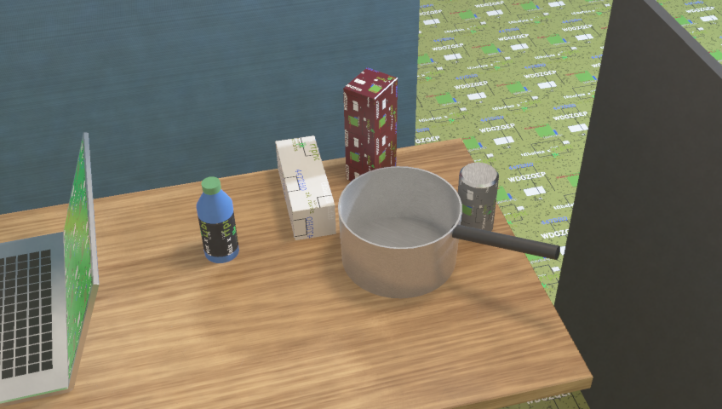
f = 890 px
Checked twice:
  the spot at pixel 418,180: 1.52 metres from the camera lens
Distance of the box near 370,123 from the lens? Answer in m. 1.54
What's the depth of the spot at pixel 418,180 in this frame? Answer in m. 1.52
